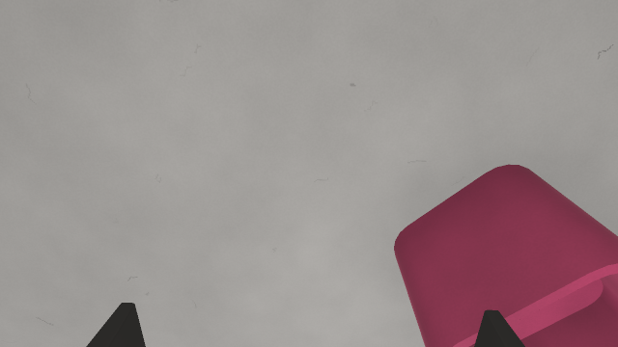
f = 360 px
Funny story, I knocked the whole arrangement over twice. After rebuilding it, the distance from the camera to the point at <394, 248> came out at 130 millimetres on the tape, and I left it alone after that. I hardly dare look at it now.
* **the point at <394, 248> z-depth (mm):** 130
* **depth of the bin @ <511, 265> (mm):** 87
